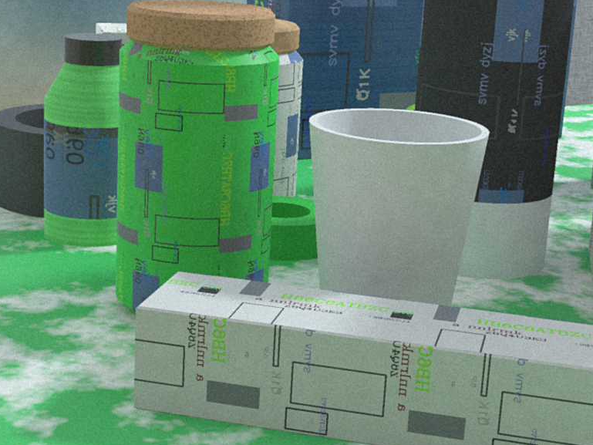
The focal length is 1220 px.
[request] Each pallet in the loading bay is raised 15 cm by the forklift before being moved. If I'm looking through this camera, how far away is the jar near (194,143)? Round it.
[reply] roughly 51 cm
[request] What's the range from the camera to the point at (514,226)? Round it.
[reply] roughly 62 cm
